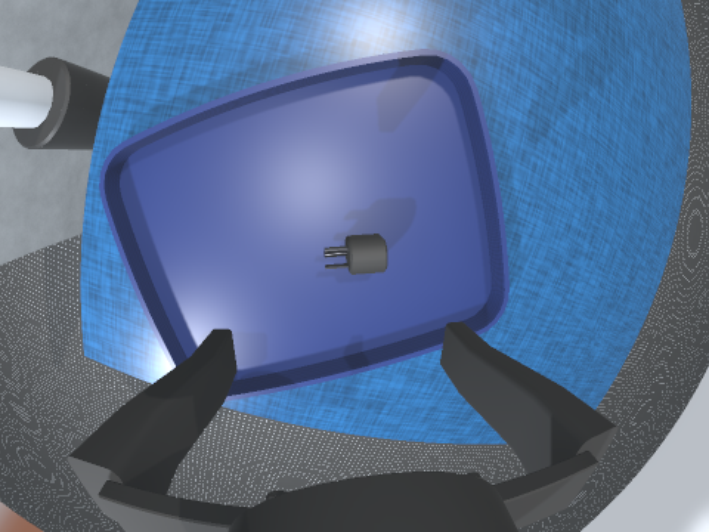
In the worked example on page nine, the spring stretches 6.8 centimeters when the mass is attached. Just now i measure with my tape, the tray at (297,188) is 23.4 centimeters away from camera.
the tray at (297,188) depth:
23.4 centimeters
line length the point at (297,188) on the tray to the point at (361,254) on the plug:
7.2 centimeters
